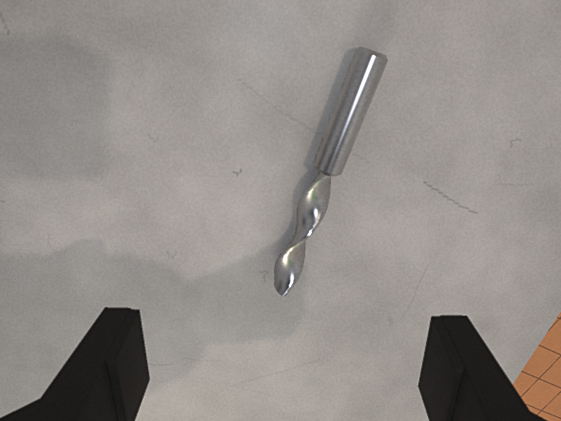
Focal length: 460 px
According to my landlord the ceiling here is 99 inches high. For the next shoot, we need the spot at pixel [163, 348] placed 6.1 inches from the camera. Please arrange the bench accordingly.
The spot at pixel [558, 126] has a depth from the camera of 6.1 inches.
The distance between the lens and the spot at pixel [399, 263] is 6.9 inches.
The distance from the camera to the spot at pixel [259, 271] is 6.9 inches.
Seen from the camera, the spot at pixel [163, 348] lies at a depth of 7.4 inches.
